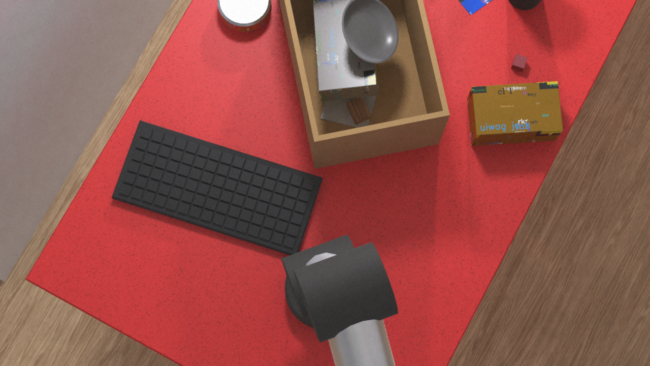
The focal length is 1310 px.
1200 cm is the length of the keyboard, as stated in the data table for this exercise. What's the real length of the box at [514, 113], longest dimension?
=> 14 cm
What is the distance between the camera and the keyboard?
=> 202 cm
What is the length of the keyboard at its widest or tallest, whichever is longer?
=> I think there's been a mix-up: it looks like 30 cm, not 1200 cm.
